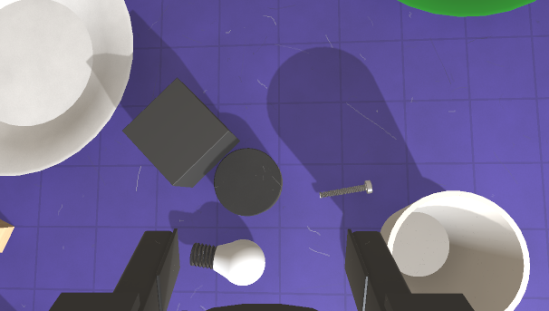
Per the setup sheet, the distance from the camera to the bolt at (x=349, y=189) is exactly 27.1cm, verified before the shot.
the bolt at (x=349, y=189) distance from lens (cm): 27.1
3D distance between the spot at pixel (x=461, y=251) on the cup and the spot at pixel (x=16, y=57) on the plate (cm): 32.6
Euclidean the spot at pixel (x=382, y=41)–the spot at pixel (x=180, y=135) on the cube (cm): 15.1
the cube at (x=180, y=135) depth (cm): 24.1
